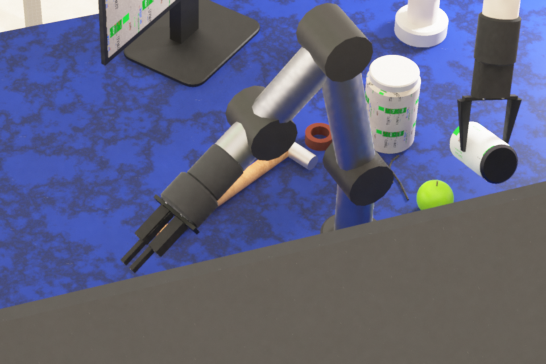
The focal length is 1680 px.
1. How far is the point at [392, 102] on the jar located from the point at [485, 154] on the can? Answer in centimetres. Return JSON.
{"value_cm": 20}
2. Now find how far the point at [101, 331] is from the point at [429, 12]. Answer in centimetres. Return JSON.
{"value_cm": 125}
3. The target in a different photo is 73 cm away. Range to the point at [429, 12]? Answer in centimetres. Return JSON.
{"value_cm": 301}
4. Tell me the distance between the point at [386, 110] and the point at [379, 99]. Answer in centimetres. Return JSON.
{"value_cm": 2}
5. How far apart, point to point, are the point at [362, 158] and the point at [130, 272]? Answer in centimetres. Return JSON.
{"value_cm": 41}
